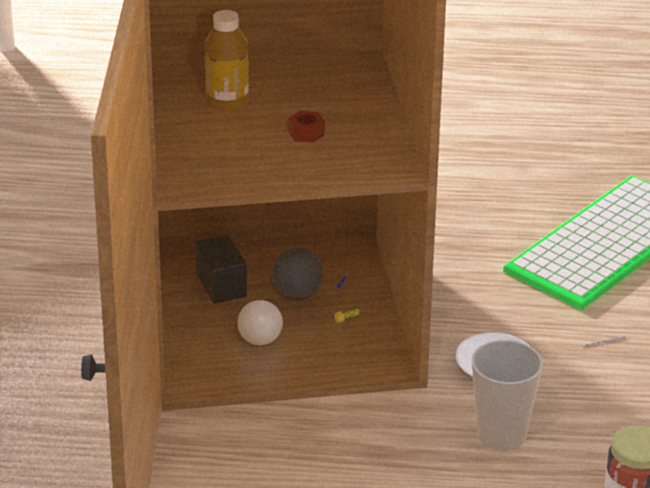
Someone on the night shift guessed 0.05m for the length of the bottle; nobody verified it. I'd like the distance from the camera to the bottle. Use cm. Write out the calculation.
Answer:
Real size ≈ 12.3 cm
Edges: (225, 10), (227, 110)
Size in the image = √((227 - 225)² + (110 - 10)²) = 100 px
Focal length ≈ 2110 px
Distance = focal length · real size / size in the image = 2110 · 12.3 / 100 = 259.5 cm
